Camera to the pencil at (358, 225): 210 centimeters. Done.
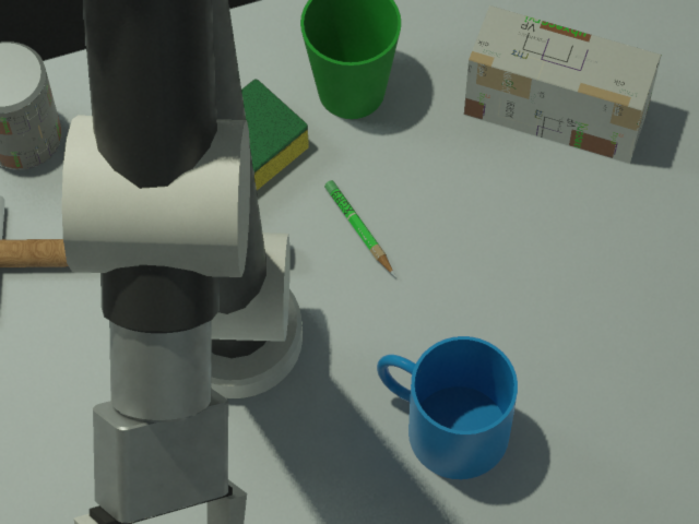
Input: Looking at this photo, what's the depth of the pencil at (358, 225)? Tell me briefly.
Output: 210 centimeters from the camera.
